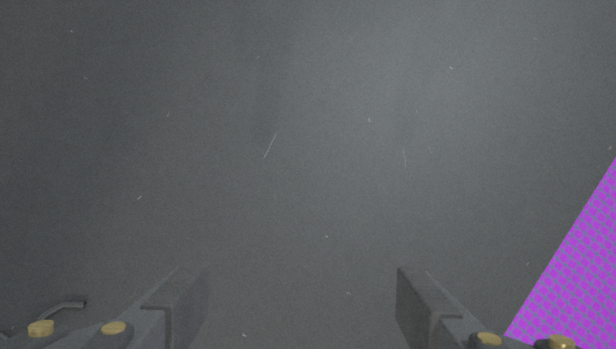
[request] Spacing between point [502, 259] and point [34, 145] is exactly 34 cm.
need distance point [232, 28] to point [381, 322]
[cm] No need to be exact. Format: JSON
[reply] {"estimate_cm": 24}
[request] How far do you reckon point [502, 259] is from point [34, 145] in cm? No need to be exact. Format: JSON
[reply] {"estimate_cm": 34}
